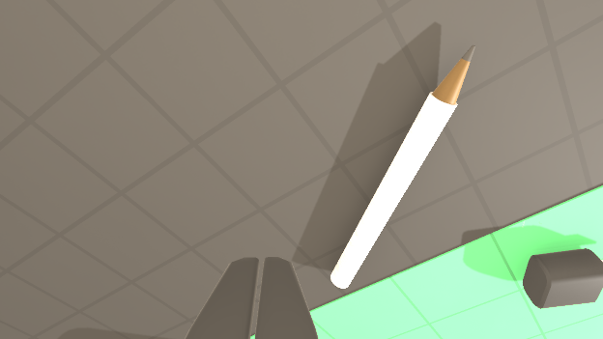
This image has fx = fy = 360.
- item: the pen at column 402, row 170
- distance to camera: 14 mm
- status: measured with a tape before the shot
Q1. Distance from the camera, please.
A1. It looks closer to 14.3 centimeters, so I'd double-check that 14 mm.

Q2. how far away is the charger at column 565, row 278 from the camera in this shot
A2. 17.3 centimeters

